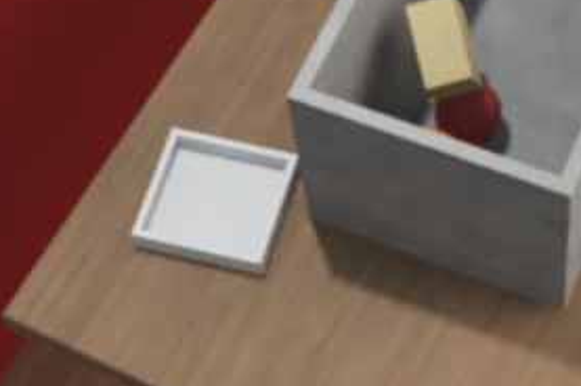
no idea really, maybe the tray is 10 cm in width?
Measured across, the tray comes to 13 cm.
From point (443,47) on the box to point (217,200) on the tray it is 27 cm.
